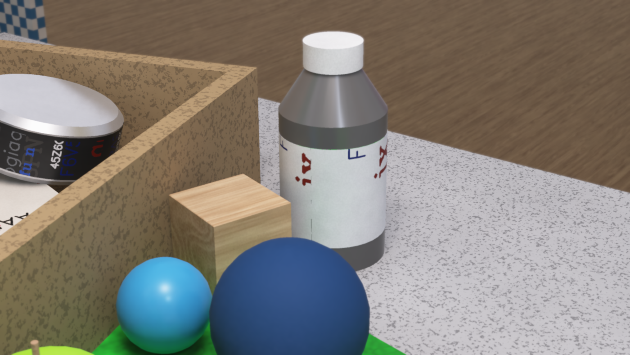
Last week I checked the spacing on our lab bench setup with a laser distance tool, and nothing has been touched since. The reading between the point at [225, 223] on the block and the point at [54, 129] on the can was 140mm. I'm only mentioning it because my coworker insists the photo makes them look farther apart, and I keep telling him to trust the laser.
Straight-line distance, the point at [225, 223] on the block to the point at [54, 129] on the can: 140mm.
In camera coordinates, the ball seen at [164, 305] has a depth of 497mm.
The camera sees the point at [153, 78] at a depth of 698mm.
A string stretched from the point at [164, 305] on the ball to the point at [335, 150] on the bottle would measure 136mm.
